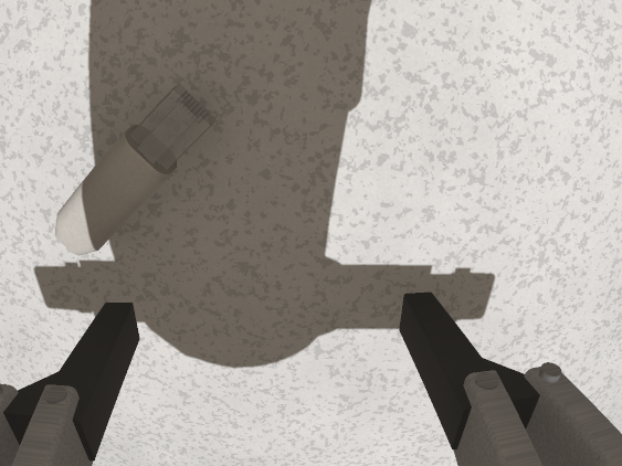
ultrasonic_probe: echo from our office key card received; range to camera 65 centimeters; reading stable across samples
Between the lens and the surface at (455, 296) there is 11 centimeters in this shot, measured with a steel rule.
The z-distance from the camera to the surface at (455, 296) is 11 centimeters.
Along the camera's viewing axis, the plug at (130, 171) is 8 centimeters out.
